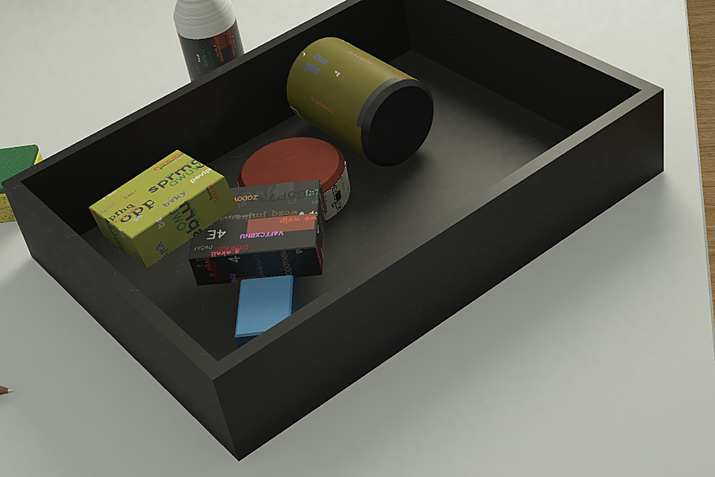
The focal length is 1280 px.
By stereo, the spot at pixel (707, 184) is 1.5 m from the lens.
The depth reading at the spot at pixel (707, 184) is 1.5 m.
